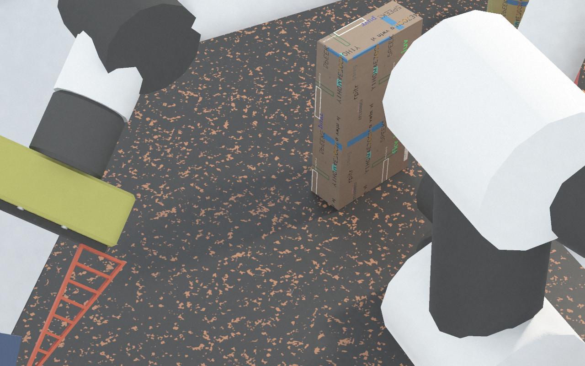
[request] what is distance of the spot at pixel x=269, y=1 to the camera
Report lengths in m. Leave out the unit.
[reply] 1.016
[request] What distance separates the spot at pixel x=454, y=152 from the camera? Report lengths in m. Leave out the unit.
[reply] 0.851
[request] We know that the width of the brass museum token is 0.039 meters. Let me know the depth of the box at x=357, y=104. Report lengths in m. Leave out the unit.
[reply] 1.268
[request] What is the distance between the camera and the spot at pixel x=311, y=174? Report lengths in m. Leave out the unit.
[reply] 1.347
